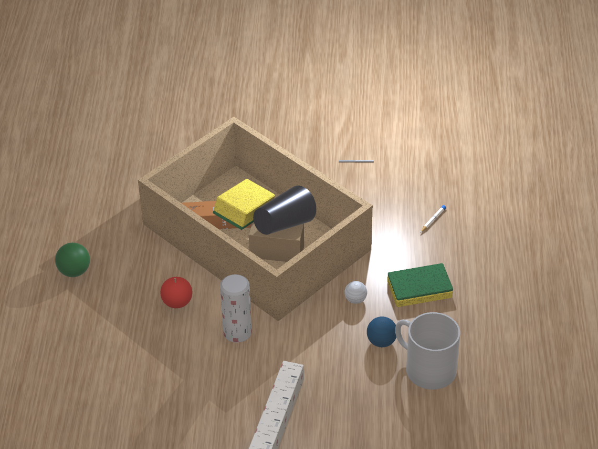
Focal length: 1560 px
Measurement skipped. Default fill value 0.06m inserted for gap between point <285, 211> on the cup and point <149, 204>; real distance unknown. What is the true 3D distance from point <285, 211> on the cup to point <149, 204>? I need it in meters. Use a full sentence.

As the crow flies, point <285, 211> on the cup to point <149, 204> is 0.28m.

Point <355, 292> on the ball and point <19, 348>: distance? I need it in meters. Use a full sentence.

A straight line from point <355, 292> on the ball to point <19, 348> would be 0.63m long.

